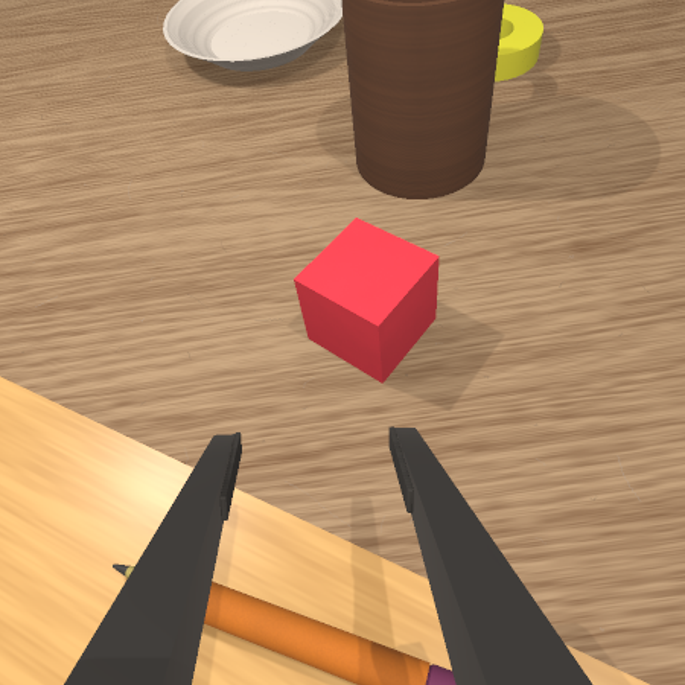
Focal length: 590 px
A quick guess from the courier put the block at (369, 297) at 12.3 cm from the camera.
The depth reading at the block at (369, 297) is 24.4 cm.
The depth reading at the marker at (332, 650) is 20 cm.
